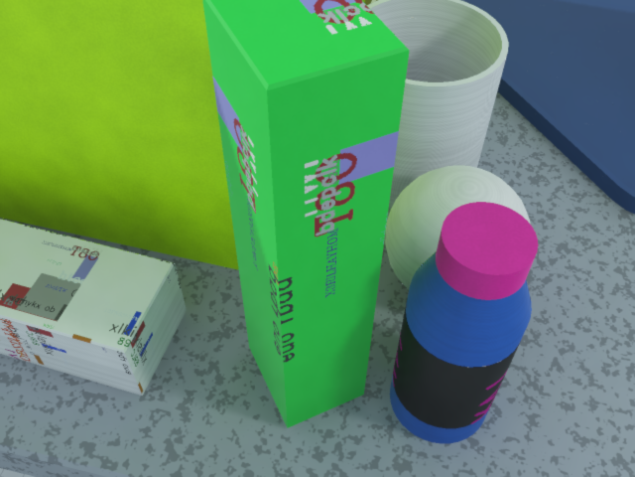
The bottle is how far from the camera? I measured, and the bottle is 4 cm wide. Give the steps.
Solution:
Physical size = 4.0 cm, as given
Opposite edges: (408, 298), (518, 346)
Apparent size = √((518 − 408)² + (346 − 298)²) = 120 px
Focal length ≈ 670 px
Depth = focal length × physical size / apparent size = 670 × 4.0 / 120 = 22.3 cm
